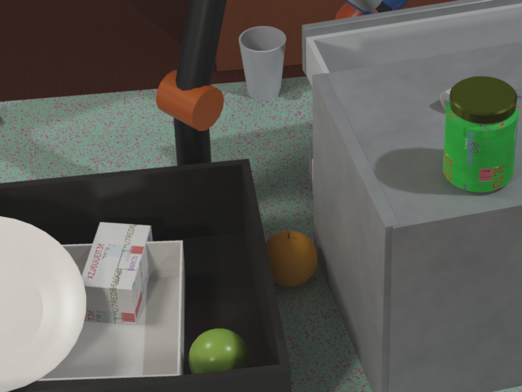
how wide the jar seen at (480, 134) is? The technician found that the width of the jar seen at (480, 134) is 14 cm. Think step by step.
True size = 14.0 cm, as given
No estimate is needed, so the answer is 14.0 cm.
